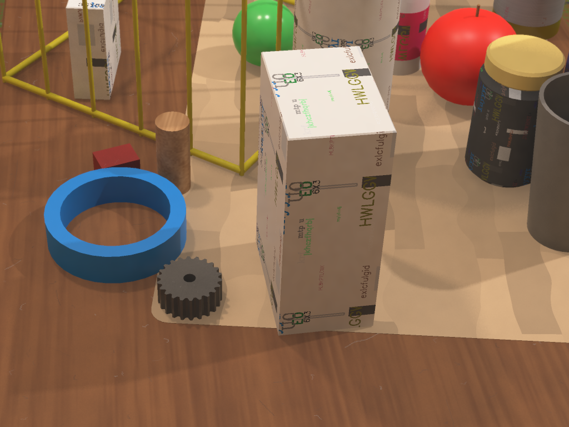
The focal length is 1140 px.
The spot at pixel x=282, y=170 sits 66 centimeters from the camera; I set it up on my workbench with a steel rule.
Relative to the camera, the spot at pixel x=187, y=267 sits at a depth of 75 centimeters.
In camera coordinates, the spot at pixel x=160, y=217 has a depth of 82 centimeters.
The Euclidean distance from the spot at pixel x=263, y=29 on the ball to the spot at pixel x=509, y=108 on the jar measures 23 centimeters.
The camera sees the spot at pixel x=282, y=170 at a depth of 66 centimeters.
